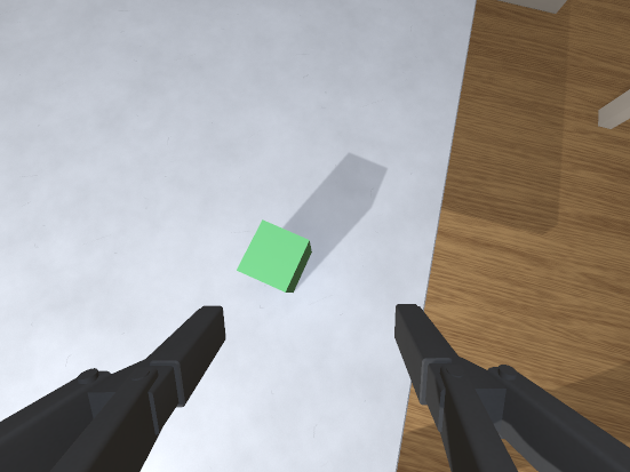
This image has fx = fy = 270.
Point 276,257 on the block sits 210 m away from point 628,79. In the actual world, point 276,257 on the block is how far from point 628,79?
I think there's been a mix-up: it looks like 1.917 m, not 210 m.
